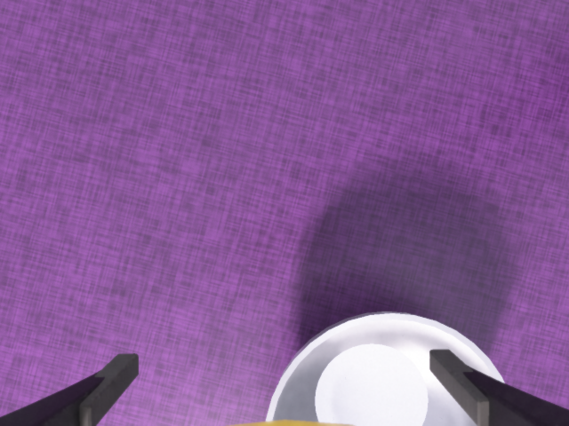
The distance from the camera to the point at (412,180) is 21.3 centimeters.
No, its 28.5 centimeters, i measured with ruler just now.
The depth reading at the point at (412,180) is 28.5 centimeters.
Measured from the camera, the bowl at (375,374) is 27.8 centimeters away.
